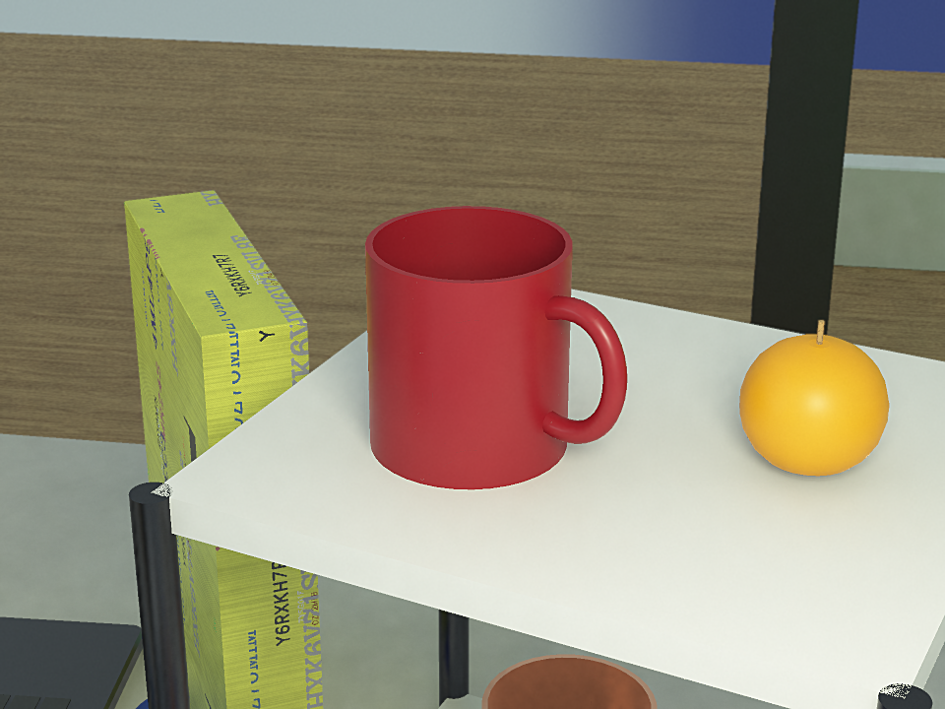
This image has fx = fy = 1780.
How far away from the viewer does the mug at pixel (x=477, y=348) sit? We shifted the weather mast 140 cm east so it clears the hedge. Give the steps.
Actual size ~ 10.9 cm
Edge pixels: (368, 350), (621, 343)
Size in pixels = sqrt((621 - 368)**2 + (350 - 343)**2) = 253 px
Distance from the camera = focal length * actual size / size in pixels = 1780 * 10.9 / 253 = 76.7 cm
